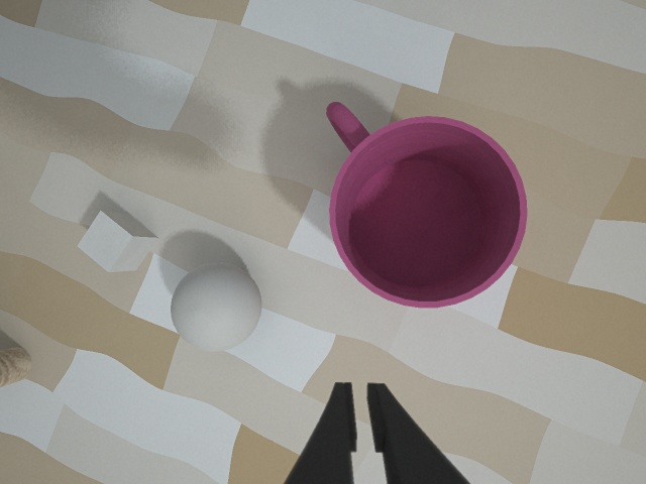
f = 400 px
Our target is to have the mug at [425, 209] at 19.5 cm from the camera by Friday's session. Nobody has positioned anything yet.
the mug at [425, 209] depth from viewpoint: 26.3 cm
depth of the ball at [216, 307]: 23.3 cm
